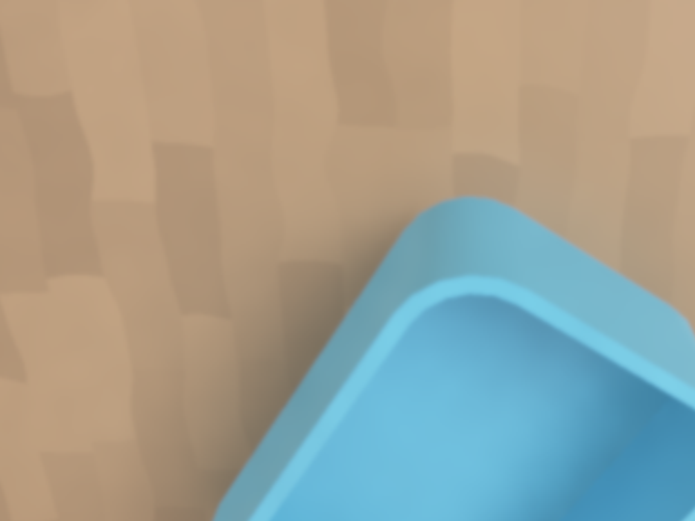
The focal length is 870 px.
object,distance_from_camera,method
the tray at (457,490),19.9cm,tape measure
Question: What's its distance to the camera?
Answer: 19.9cm.

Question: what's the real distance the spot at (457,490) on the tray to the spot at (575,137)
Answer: 8.7cm.

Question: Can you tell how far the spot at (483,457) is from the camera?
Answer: 19.4cm.

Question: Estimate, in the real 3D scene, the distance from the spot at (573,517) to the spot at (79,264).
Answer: 12.1cm.

